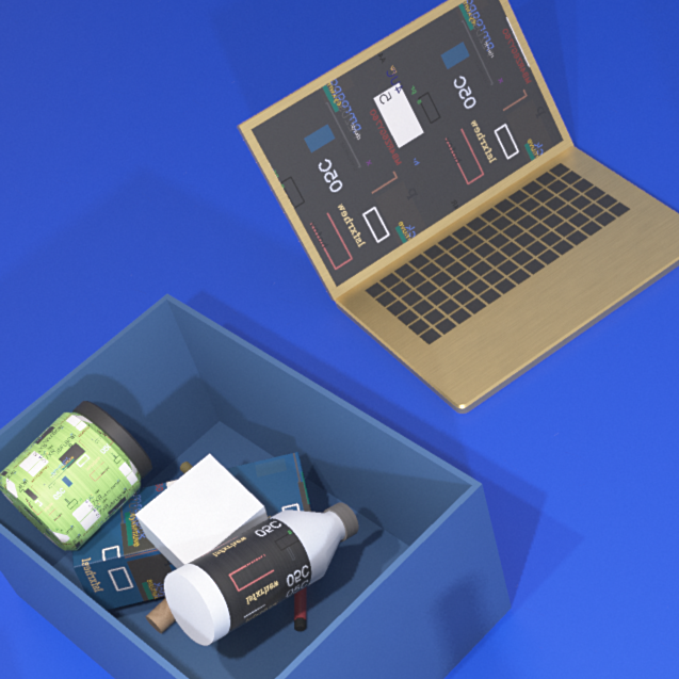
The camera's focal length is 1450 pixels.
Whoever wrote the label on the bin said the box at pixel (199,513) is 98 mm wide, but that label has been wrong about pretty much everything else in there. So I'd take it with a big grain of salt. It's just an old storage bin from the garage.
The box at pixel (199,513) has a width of 85 mm.
